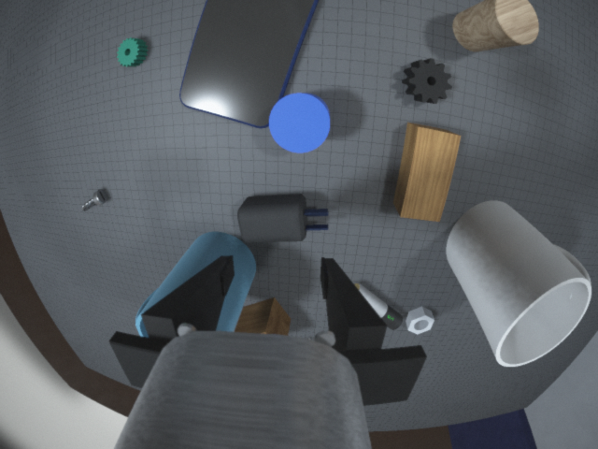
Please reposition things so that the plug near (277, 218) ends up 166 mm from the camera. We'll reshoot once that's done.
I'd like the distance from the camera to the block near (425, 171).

approx. 167 mm

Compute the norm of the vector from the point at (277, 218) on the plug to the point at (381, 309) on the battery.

approx. 134 mm

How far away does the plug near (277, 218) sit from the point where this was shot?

approx. 188 mm

